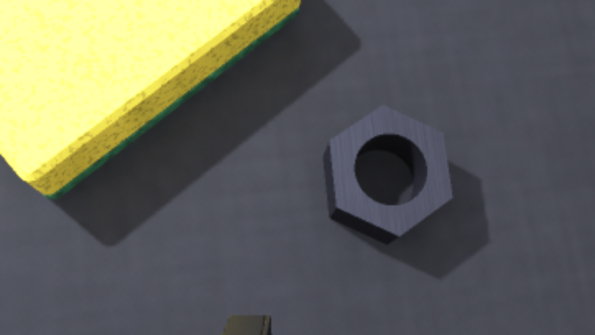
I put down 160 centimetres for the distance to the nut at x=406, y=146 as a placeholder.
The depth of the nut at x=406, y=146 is 24.1 centimetres.
